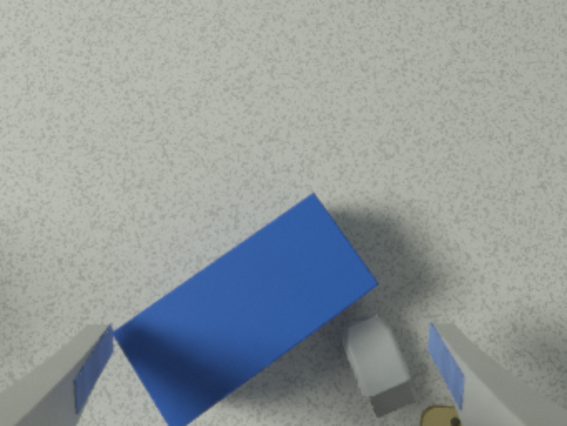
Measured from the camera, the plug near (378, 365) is 194 mm away.
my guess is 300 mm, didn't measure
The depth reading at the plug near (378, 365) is 194 mm.
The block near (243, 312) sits 171 mm from the camera.
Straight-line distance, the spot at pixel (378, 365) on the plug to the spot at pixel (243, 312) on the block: 57 mm.
